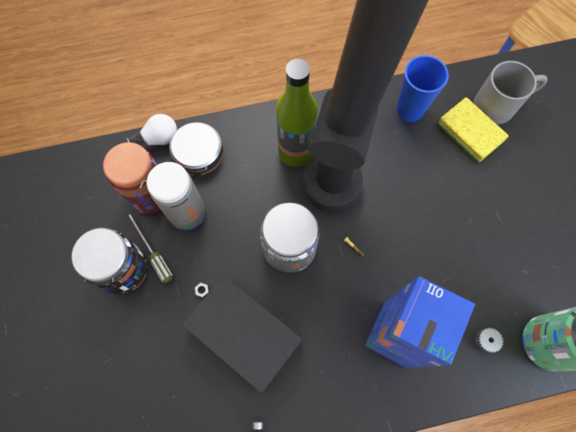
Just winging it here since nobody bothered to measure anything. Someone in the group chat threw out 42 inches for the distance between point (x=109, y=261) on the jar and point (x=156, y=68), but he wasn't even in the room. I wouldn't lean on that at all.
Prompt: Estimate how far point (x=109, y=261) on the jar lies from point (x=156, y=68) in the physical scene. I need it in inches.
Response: 58.8 inches

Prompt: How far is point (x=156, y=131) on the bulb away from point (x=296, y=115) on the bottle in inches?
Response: 10 inches

